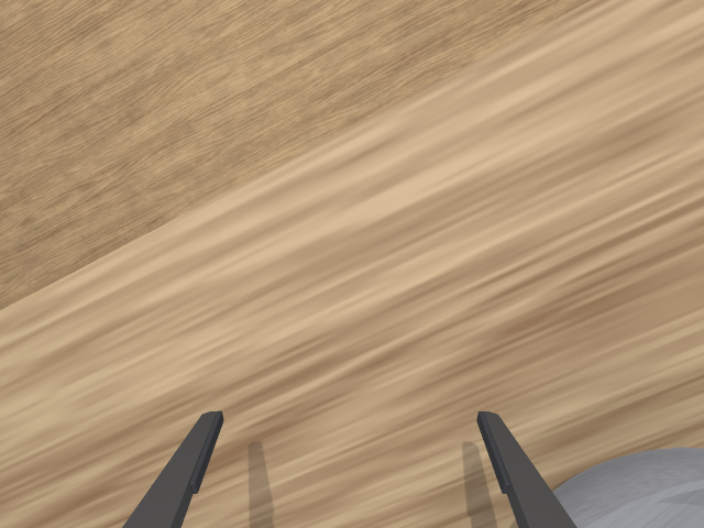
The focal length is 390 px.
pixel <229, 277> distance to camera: 13.2 cm
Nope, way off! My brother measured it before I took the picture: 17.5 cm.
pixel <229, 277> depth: 17.5 cm
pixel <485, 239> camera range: 17.1 cm
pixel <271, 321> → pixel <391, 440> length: 8.7 cm
